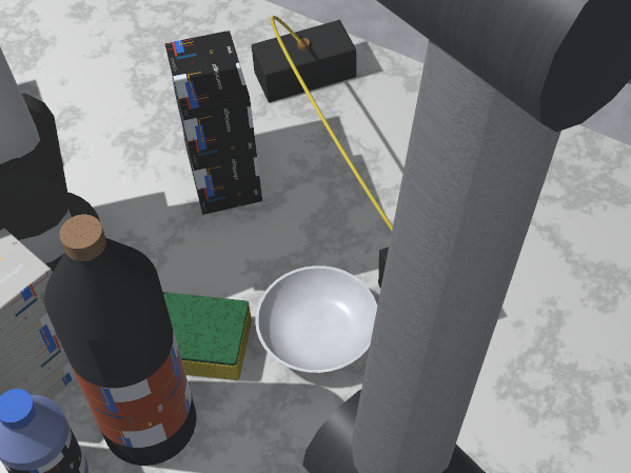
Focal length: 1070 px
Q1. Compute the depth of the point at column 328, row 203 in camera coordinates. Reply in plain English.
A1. Maybe 1164mm.

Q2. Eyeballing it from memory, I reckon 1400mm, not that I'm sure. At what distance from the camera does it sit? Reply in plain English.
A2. 1164mm or so.

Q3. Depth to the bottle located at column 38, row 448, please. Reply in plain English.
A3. About 896mm from the camera.

